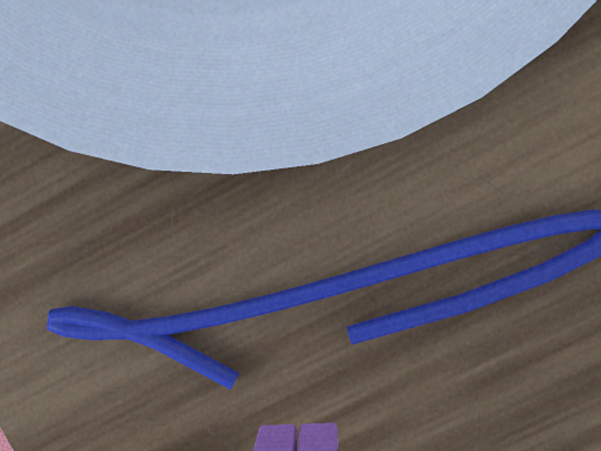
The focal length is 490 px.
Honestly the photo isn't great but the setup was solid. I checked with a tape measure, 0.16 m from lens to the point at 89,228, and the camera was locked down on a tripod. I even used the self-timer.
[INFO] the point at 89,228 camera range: 0.16 m.
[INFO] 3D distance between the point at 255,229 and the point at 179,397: 0.06 m.
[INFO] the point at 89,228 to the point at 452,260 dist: 0.12 m.
